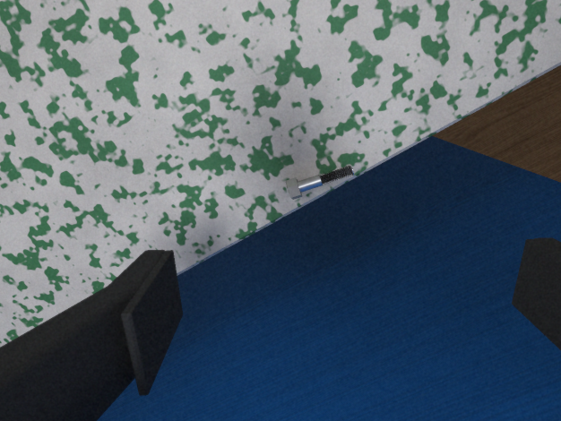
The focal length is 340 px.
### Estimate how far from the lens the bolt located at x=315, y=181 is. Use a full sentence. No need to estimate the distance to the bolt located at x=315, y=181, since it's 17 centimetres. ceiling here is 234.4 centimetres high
Along the camera's viewing axis, the bolt located at x=315, y=181 is 17 centimetres out.

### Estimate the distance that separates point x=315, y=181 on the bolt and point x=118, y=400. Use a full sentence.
The straight-line distance between point x=315, y=181 on the bolt and point x=118, y=400 is 52.5 centimetres.

